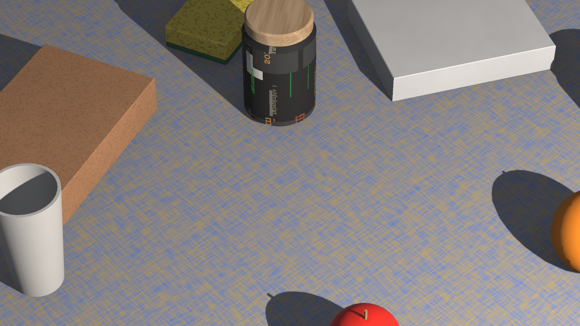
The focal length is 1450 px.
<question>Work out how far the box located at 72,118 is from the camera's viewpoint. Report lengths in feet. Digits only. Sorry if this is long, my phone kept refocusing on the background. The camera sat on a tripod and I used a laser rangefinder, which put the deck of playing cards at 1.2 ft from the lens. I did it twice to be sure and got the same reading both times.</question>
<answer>4.6</answer>
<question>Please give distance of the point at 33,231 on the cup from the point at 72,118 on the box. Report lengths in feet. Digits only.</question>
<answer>0.7</answer>
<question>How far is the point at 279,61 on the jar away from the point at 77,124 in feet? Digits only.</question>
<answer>0.7</answer>
